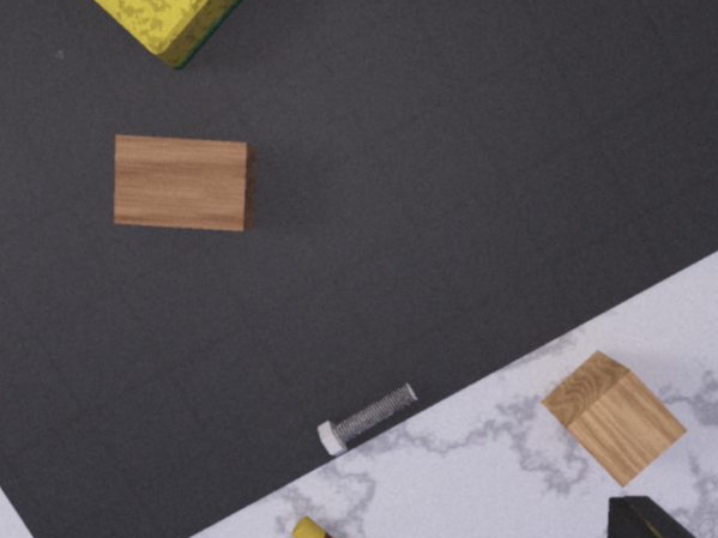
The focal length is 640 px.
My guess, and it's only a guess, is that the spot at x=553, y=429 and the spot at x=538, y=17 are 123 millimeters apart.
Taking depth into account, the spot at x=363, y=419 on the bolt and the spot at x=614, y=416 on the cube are 94 millimeters apart.
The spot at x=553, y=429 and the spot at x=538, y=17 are 166 millimeters apart.
